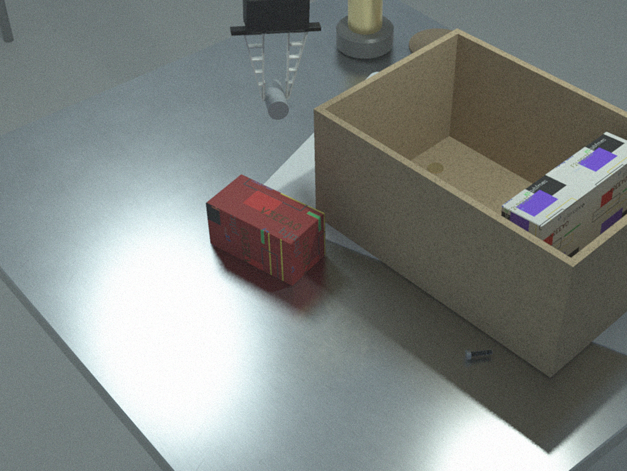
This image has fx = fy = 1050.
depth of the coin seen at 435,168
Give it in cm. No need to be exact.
143 centimeters
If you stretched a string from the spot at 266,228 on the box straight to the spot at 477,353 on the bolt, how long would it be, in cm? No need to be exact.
29 centimeters
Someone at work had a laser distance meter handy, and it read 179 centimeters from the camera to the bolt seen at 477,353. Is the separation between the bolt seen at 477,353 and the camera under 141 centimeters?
no
